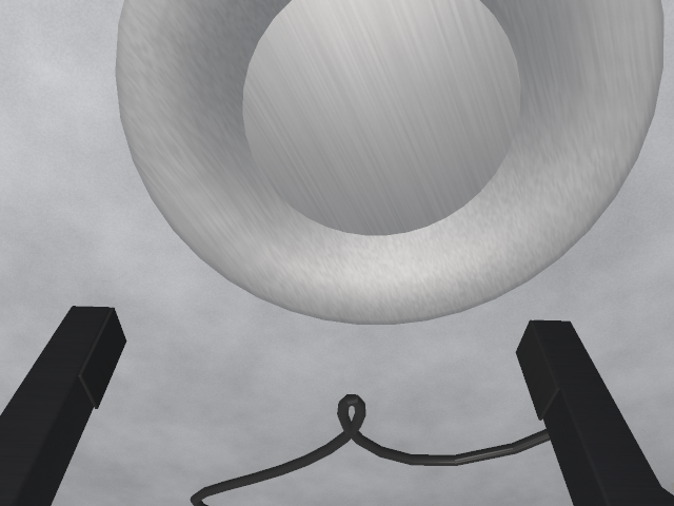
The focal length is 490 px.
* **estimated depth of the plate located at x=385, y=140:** 174 mm
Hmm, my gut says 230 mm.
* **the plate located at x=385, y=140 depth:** 174 mm
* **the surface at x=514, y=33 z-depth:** 151 mm
